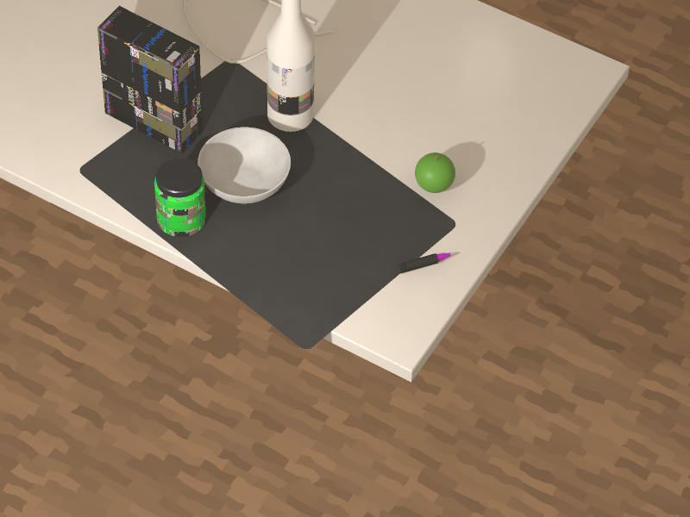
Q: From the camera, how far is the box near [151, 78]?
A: 3.52 m
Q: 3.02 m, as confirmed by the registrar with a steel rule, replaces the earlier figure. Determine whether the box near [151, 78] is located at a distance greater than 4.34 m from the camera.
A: nope
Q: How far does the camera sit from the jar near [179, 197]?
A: 2.95 m
